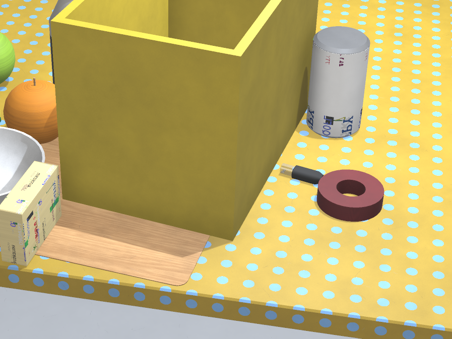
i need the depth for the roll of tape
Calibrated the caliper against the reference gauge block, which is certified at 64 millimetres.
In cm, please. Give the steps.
True span ~ 7.0 cm
Edges: (317, 190), (382, 200)
Apparent span = sqrt((382 - 317)**2 + (200 - 190)**2) = 66 px
Focal length ~ 1050 px
Depth = focal length * true span / apparent span = 1050 * 7.0 / 66 = 111.4 cm
